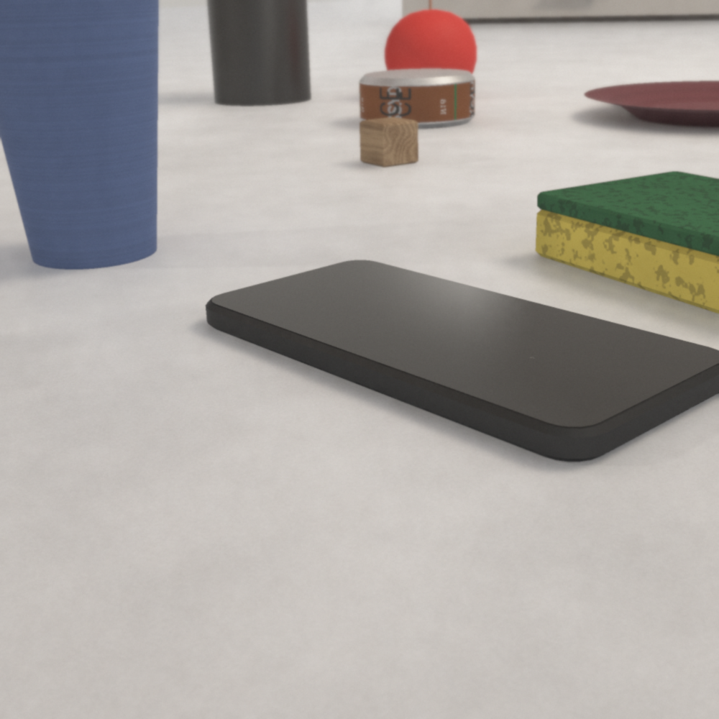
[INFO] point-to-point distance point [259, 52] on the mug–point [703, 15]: 61.4 inches.
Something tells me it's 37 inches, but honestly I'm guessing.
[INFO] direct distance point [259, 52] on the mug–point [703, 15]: 61.4 inches.
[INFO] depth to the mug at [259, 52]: 33.9 inches.
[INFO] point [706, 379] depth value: 9.7 inches.
